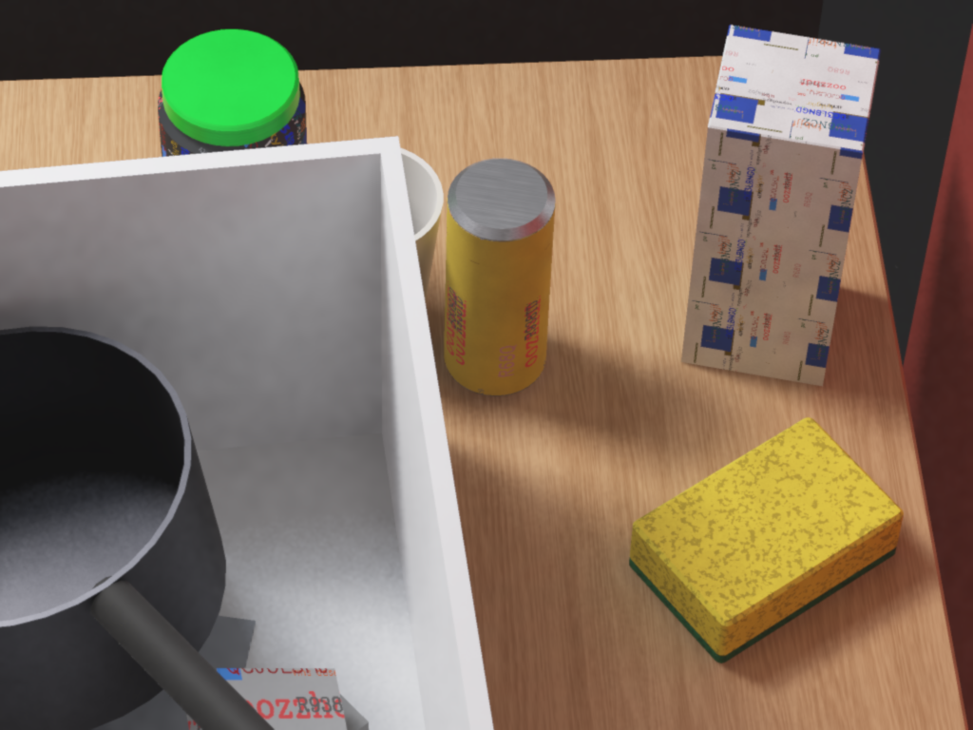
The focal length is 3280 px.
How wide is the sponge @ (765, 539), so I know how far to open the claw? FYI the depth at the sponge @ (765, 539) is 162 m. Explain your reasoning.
162 m can't be right, so I'll go by the picture.
Distance ≈ 161.9 cm
Edge pixels: (722, 469), (810, 607)
Size in pixels = √((810 − 722)² + (607 − 469)²) = 164 px
True size = distance × size in pixels / focal length = 161.9 × 164 / 3280 = 8.1 cm
